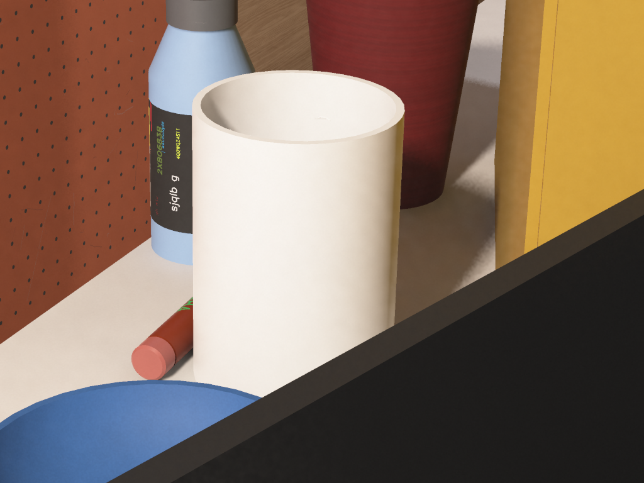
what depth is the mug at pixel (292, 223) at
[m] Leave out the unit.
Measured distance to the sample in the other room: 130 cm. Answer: 0.61
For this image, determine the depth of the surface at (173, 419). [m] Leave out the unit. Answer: 0.604
